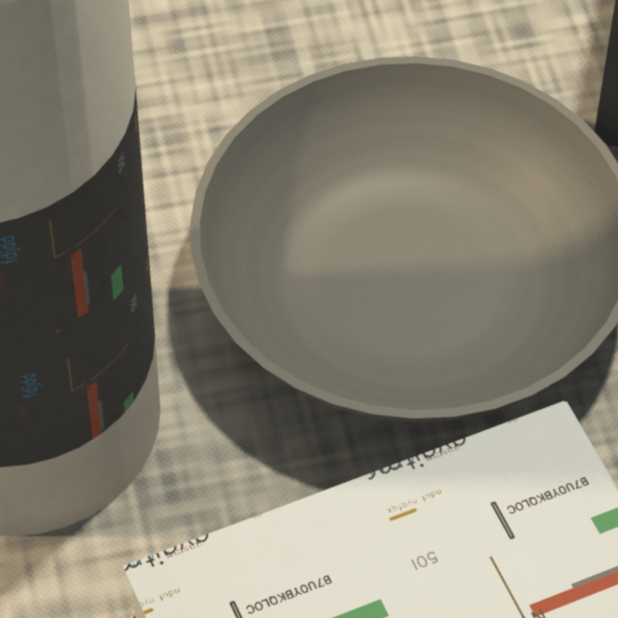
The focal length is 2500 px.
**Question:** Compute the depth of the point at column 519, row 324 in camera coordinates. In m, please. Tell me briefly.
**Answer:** I'd say 0.79 meters.

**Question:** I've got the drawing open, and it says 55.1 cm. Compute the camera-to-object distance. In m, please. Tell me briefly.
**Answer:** It's 0.551 meters.

